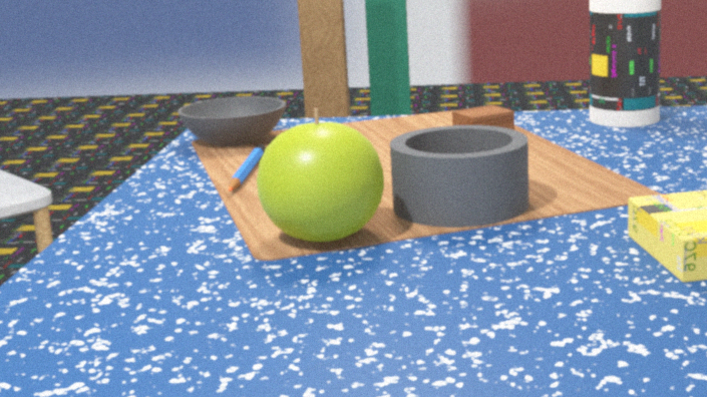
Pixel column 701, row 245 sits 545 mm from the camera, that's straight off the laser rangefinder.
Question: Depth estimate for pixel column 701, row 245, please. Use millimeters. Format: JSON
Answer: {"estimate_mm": 545}

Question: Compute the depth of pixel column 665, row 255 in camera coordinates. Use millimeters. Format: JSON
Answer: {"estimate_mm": 571}

